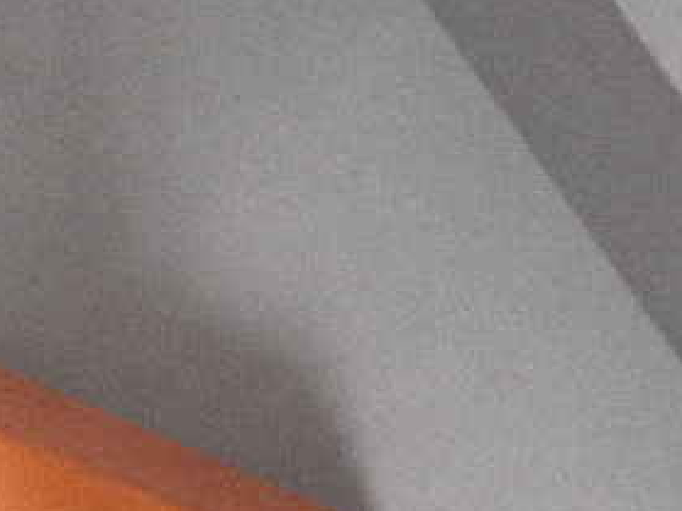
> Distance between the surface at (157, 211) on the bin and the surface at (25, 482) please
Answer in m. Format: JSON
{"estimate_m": 0.054}
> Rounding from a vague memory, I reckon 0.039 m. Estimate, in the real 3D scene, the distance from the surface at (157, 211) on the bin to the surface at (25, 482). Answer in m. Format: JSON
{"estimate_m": 0.054}
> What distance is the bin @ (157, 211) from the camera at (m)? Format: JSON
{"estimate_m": 0.189}
